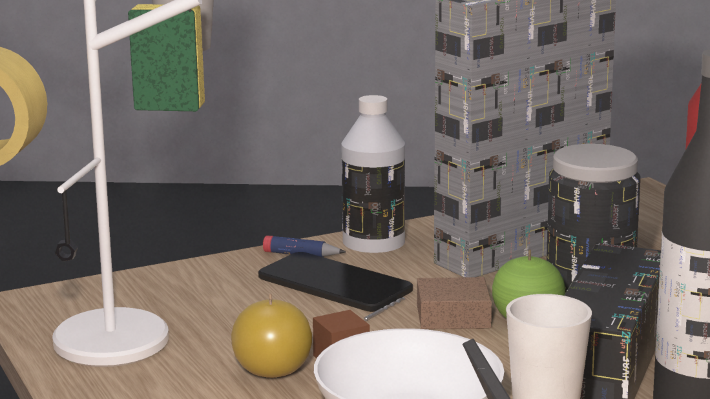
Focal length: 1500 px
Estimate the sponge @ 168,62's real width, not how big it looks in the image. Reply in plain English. The sponge @ 168,62: about 0.2 feet.
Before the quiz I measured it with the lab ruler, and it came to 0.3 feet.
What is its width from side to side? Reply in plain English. 0.3 feet wide.
